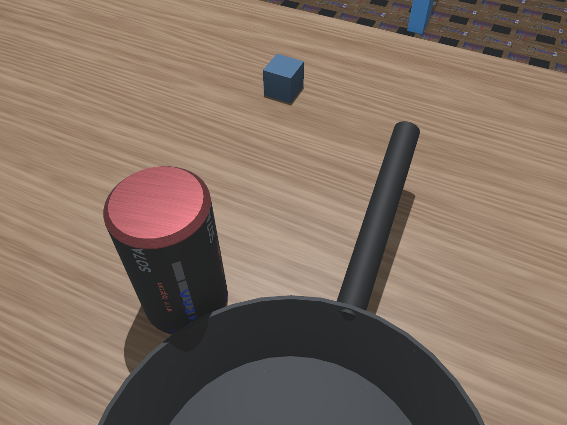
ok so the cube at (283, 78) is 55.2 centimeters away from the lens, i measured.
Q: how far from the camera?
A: 55.2 centimeters
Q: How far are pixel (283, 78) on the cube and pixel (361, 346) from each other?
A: 30.2 centimeters
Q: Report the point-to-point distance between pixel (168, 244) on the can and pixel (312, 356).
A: 14.5 centimeters
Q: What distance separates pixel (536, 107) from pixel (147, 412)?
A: 48.8 centimeters
